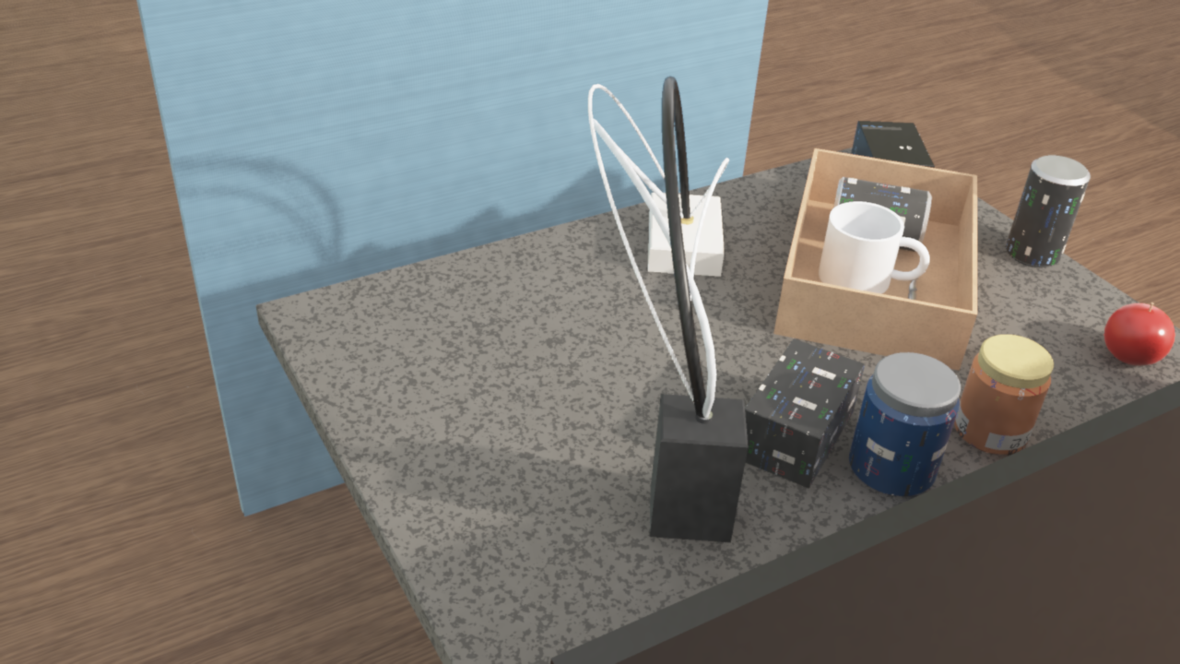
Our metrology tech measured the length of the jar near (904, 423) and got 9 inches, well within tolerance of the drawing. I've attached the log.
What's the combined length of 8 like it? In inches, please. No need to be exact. It works out to 72 inches.
